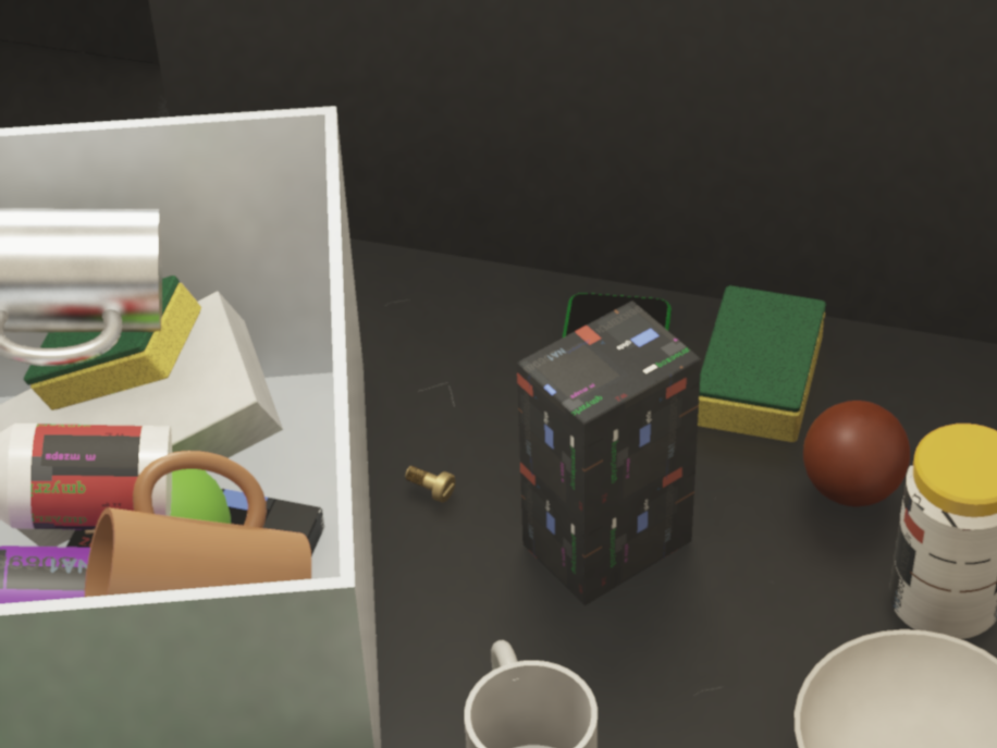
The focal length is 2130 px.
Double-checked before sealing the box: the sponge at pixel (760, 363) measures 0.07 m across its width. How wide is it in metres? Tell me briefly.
The width of the sponge at pixel (760, 363) is 0.07 m.

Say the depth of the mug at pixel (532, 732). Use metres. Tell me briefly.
Measured from the camera, the mug at pixel (532, 732) is 1.2 m away.

